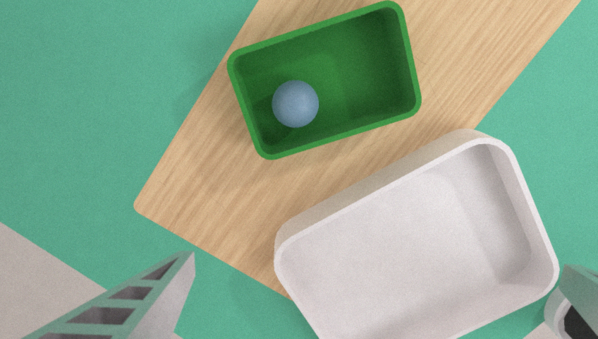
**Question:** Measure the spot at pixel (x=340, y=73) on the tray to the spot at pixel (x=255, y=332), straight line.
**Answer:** around 312 mm

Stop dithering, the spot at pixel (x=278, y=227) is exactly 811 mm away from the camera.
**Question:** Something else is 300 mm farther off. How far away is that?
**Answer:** 1111 mm

